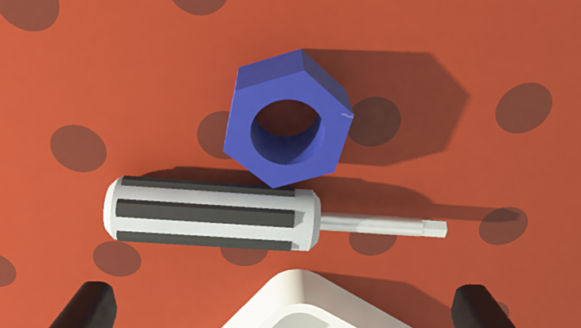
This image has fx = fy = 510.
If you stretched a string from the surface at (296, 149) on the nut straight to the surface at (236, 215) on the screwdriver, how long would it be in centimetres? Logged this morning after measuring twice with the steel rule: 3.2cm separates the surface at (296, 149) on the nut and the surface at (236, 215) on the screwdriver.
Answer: 3.2cm
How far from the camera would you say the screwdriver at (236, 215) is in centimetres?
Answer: About 18.3cm
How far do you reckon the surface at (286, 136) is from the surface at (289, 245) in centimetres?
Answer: About 4cm
